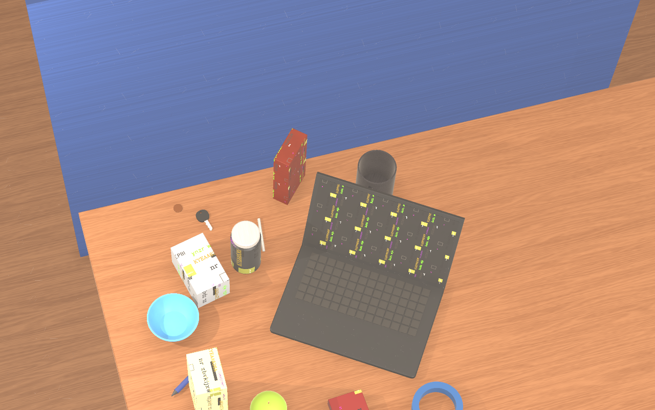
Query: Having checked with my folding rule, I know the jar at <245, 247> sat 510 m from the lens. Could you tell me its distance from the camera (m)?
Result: It looks closer to 3.39 m, so I'd double-check that 510 m.
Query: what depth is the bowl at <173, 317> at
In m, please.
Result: 3.45 m
